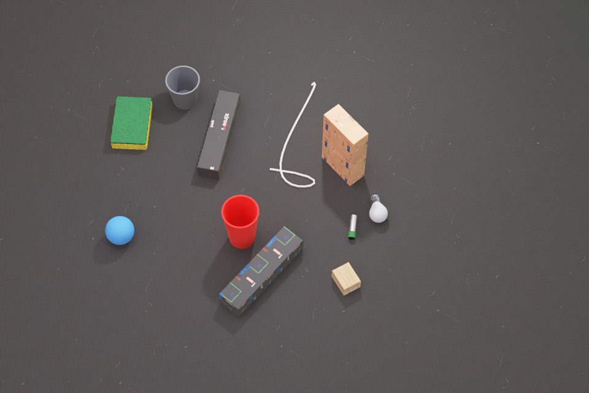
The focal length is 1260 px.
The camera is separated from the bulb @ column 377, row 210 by 2.49 metres.
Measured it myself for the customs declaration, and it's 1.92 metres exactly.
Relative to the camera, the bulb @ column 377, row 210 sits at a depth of 1.92 metres.
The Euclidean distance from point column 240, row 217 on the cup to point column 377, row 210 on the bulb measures 0.21 metres.
